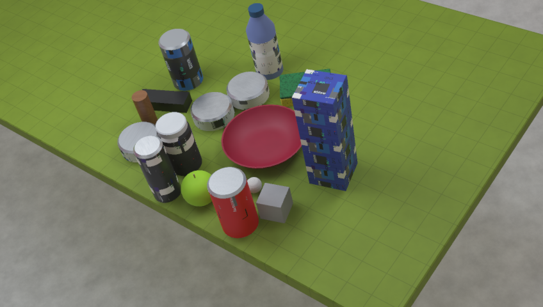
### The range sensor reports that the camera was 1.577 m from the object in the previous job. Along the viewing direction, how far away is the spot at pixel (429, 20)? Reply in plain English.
Its depth is about 1.537 m.

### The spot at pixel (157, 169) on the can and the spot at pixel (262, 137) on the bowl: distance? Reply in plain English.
~0.235 m

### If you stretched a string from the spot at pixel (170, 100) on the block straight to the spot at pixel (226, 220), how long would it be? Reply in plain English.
Roughly 0.373 m in a straight line.

